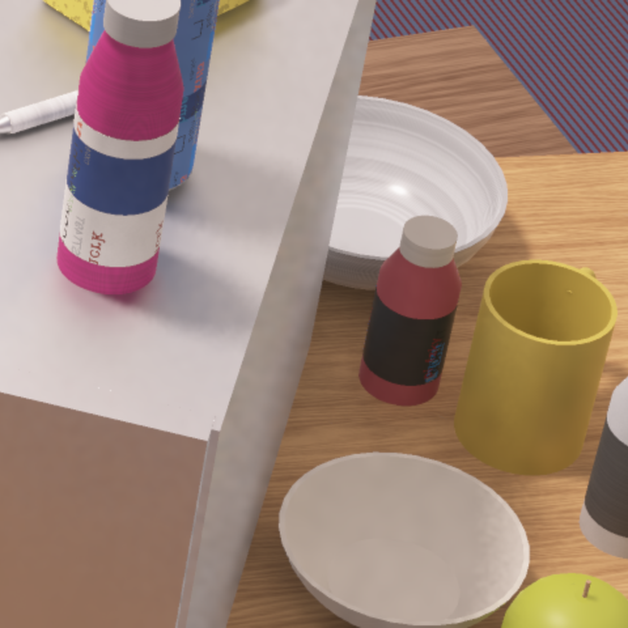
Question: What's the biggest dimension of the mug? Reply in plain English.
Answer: It measures roughly 0.12 meters.

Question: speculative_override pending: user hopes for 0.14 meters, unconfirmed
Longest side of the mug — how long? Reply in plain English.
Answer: Estimated 0.12 meters.

